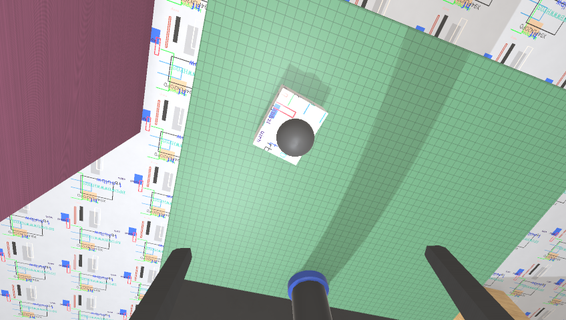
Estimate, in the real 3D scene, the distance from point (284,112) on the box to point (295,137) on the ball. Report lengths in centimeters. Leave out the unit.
5.7
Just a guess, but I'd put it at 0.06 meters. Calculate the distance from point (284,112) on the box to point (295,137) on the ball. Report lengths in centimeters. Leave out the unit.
5.7
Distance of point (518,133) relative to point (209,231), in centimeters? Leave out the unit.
58.4
